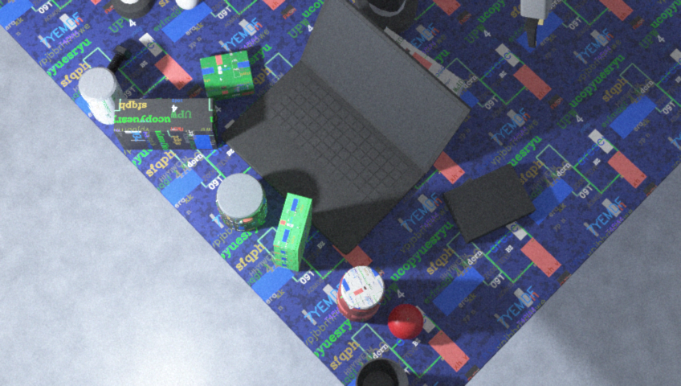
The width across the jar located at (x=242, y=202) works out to 0.09 m.
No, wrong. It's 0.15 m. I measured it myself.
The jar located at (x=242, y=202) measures 0.15 m across.
